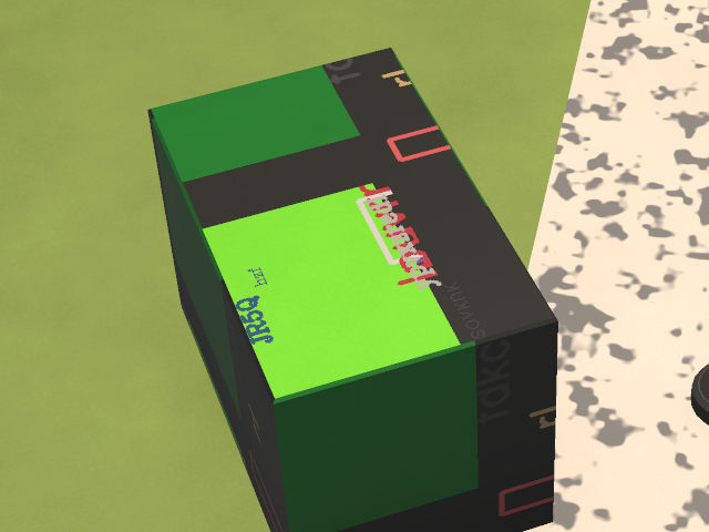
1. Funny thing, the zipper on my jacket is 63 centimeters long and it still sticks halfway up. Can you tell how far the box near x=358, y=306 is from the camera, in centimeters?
44
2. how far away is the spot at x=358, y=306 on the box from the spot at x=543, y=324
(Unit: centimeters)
4
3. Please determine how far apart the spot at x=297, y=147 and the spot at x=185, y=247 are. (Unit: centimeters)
4
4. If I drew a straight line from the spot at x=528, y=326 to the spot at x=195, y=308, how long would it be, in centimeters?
12
